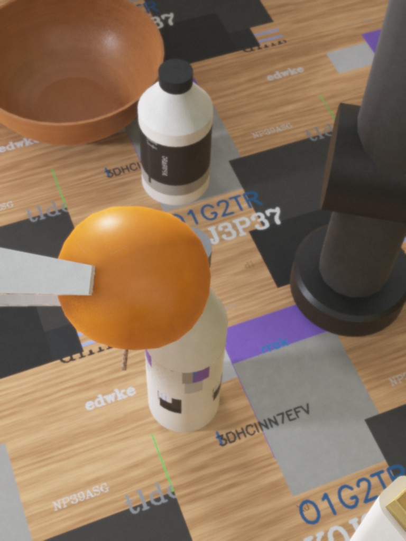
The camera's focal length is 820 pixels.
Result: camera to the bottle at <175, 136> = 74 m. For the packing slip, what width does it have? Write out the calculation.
74 m can't be right, so I'll go by the picture.
Distance ≈ 74.3 cm
Opposite edges: (139, 131), (211, 131)
Span in pixels = 211 − 139 = 72 px
True span = distance × span in pixels / focal length = 74.3 × 72 / 820 = 6.5 cm
